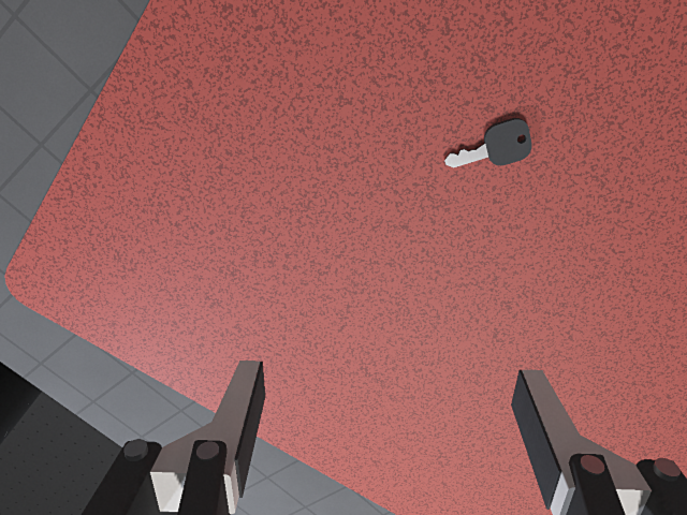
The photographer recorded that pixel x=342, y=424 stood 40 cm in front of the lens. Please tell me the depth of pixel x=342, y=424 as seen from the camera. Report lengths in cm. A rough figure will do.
40 cm.
